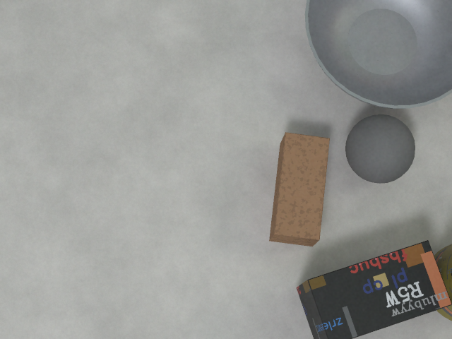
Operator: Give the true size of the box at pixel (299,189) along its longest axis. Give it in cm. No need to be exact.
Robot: 10 cm
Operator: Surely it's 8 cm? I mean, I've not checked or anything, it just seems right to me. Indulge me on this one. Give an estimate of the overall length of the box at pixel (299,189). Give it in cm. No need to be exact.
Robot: 10 cm
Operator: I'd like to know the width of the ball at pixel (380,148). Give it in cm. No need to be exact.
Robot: 6 cm
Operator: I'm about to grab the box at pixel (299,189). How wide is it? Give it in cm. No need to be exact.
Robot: 5 cm
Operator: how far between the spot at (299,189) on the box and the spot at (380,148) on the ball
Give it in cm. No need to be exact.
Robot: 8 cm
